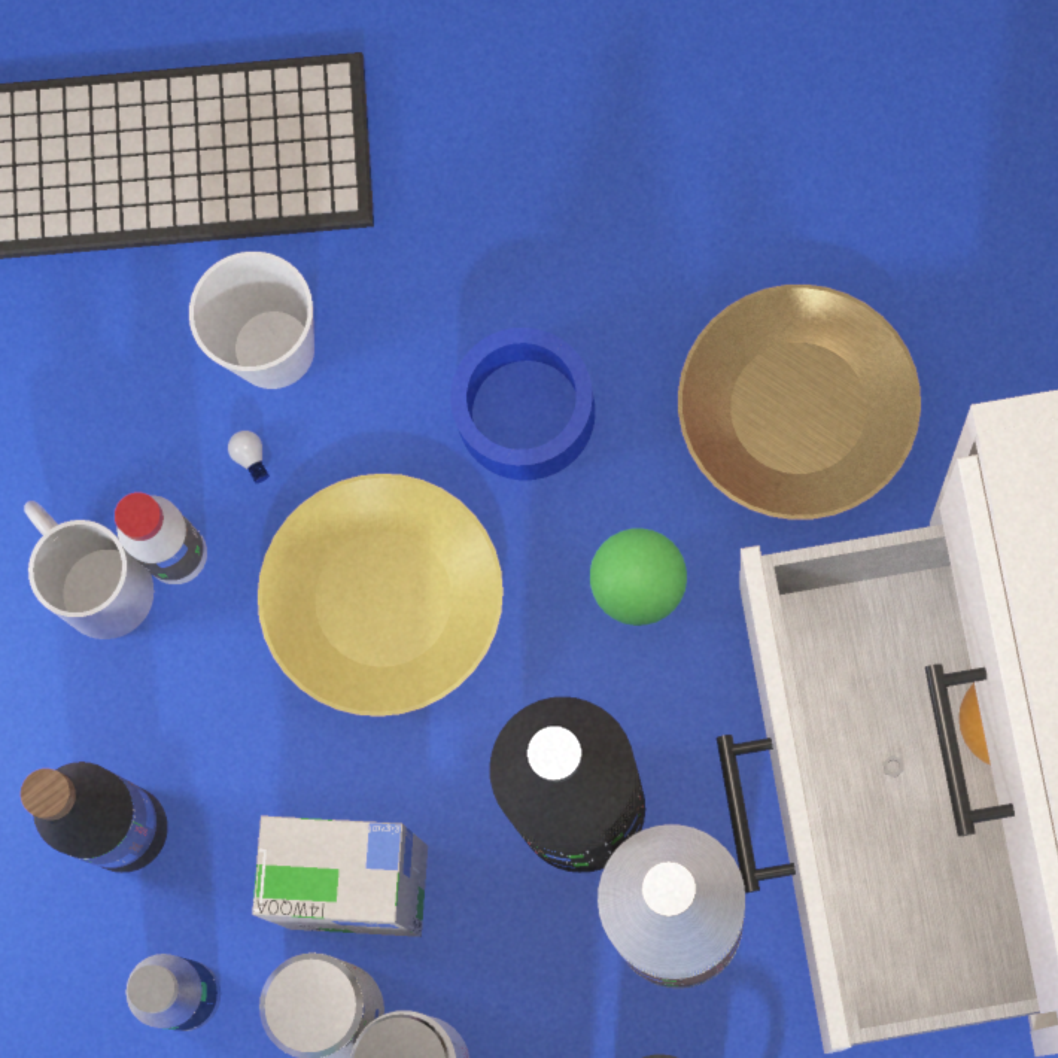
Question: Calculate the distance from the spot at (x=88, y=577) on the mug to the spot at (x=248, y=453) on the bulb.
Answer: 0.14 m

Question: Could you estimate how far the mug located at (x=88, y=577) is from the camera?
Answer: 1.96 m

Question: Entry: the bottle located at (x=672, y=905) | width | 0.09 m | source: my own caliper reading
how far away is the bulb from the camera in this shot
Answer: 2.05 m

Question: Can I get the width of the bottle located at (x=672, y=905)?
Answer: 0.09 m

